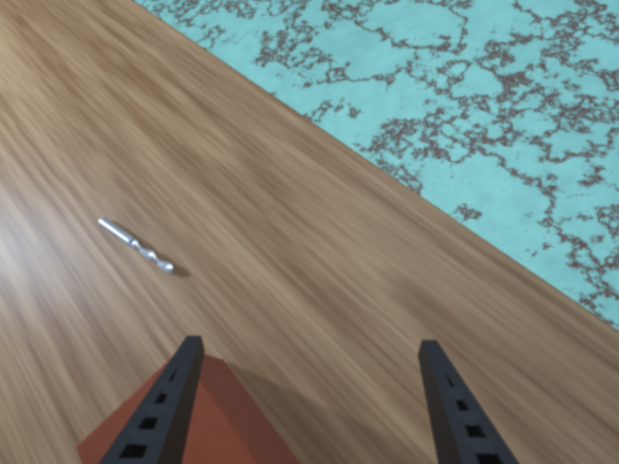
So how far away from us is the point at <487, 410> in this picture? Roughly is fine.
0.19 metres

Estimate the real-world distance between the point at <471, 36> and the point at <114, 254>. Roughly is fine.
1.51 metres

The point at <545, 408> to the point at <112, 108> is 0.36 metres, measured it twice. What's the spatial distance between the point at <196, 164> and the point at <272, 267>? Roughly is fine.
0.1 metres

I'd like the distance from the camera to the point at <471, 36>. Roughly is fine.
1.42 metres

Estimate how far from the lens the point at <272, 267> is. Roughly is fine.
0.24 metres

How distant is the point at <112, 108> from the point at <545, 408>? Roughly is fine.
0.36 metres

